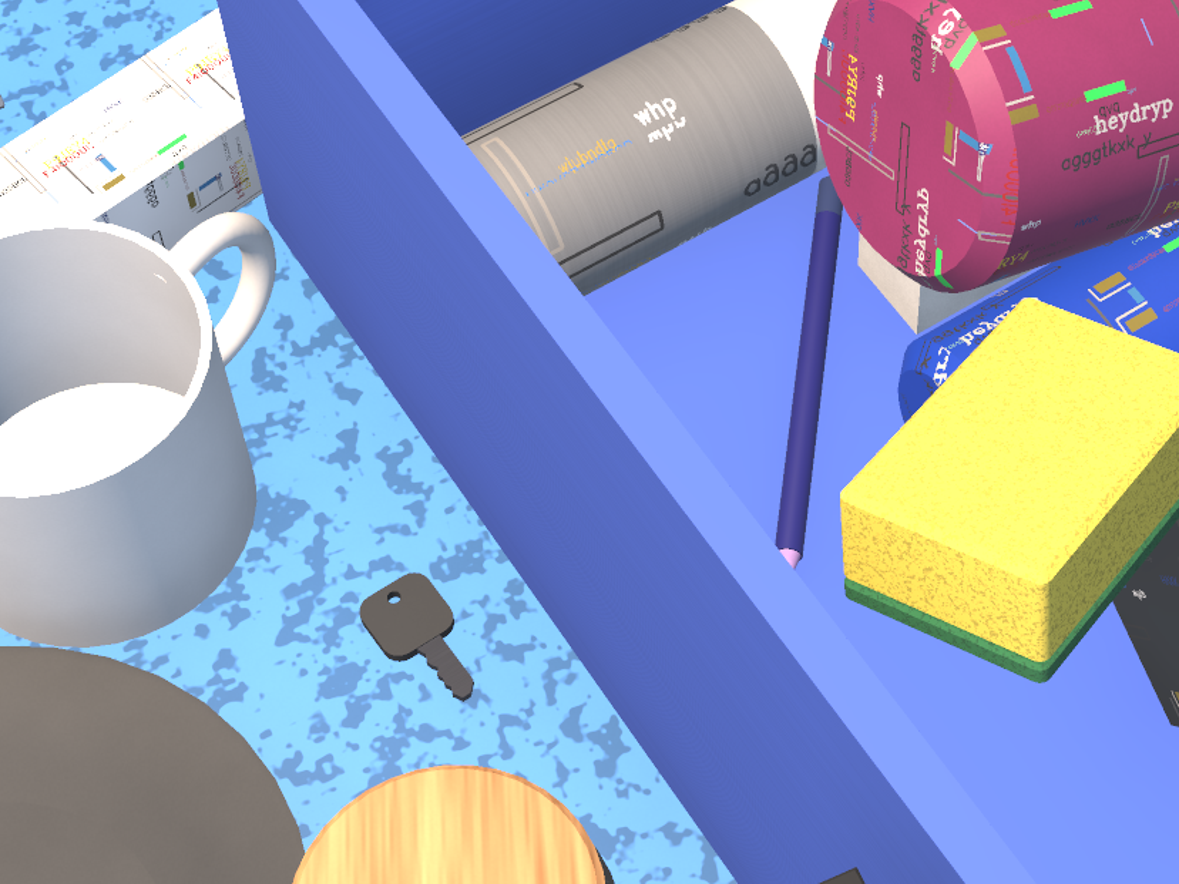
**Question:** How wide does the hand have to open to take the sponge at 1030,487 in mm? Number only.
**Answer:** 64

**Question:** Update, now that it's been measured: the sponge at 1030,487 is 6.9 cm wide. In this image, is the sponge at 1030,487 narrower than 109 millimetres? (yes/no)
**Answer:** yes

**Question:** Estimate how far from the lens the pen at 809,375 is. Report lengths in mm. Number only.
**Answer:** 926

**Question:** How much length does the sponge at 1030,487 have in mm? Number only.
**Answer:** 99

